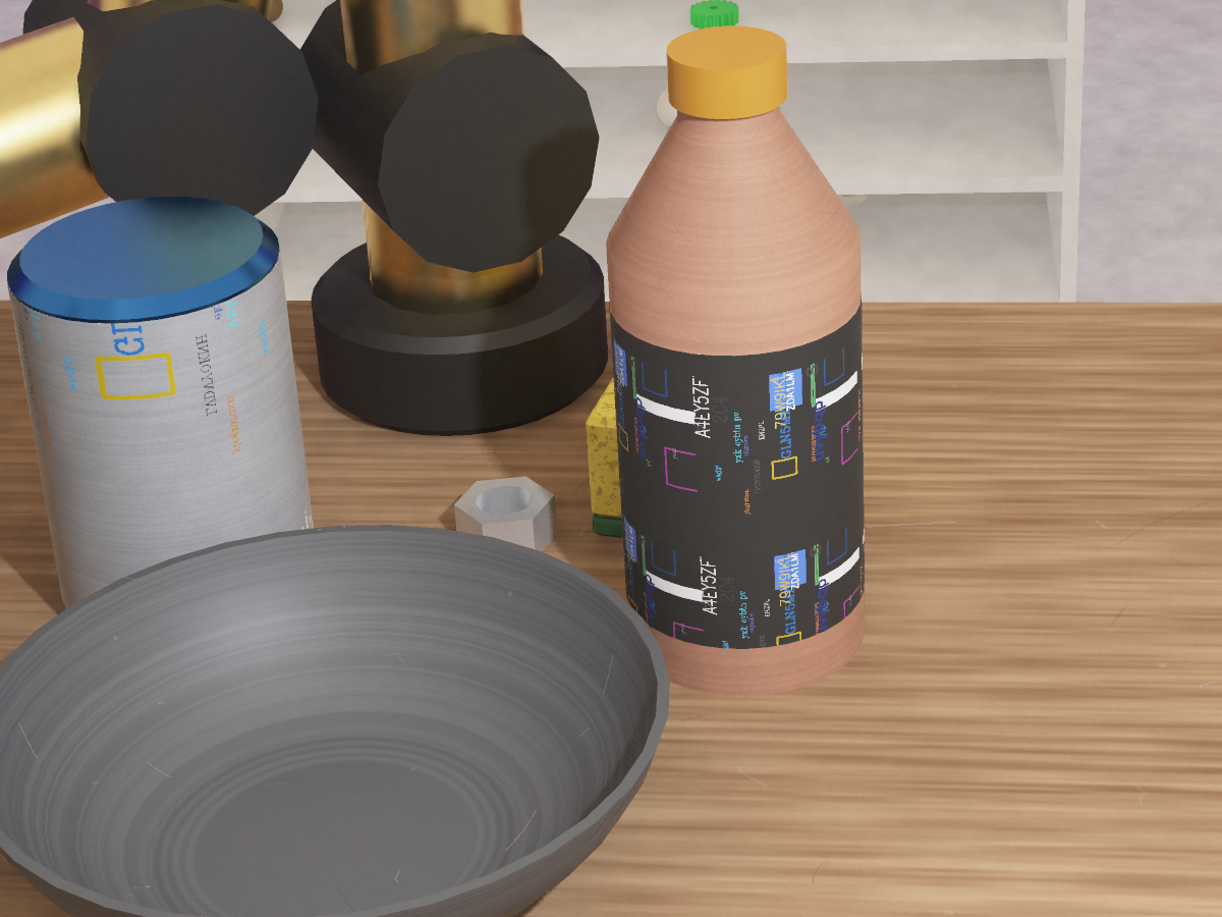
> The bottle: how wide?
64 mm.
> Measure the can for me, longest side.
102 mm.
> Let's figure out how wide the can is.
72 mm.
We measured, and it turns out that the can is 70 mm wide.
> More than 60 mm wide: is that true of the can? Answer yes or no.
Yes.
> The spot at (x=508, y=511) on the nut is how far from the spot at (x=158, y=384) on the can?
130 mm.
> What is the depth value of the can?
724 mm.
